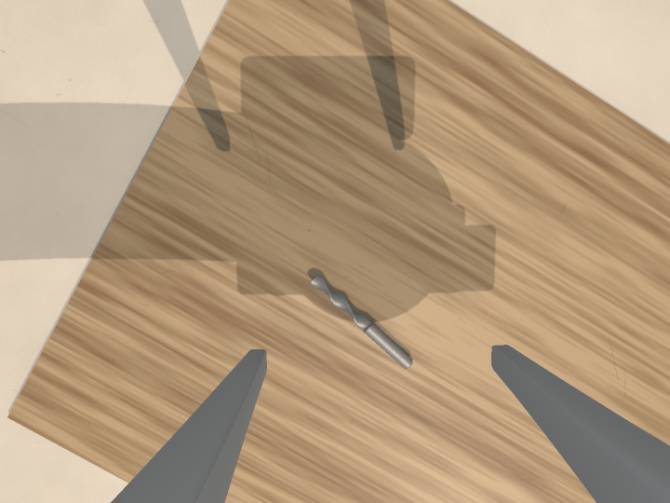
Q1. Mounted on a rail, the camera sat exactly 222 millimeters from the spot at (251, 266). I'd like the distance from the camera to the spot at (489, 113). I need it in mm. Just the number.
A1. 211

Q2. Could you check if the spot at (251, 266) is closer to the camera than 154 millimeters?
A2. No.

